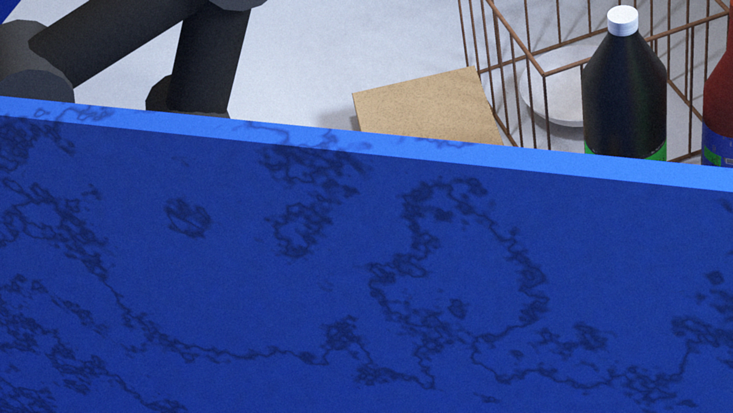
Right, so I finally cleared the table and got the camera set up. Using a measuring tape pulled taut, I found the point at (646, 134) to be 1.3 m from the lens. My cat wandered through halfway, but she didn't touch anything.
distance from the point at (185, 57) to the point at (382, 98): 0.29 m
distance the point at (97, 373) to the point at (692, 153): 0.78 m
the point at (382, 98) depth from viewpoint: 1.61 m
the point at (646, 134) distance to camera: 1.3 m
